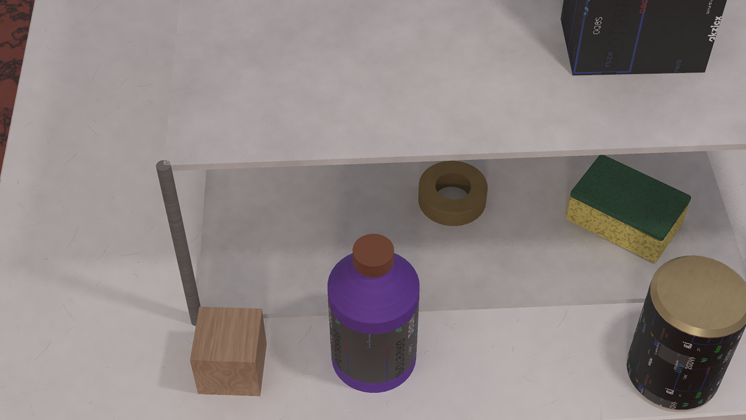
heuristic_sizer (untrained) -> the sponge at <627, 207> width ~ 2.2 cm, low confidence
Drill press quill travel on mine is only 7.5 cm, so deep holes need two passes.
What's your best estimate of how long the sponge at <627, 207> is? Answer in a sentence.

It's about 9.4 cm long.

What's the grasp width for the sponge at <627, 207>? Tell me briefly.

6.6 cm

